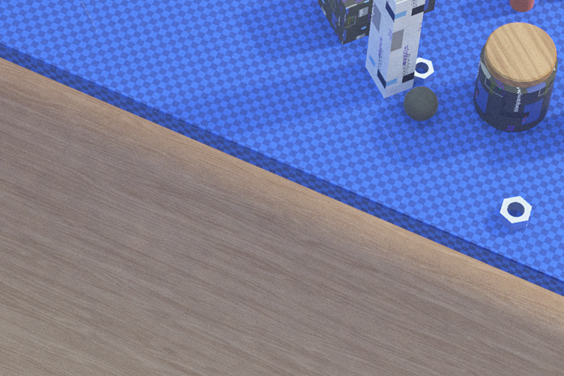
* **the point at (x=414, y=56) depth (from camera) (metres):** 3.22
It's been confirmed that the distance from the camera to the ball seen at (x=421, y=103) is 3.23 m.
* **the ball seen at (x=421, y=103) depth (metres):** 3.23
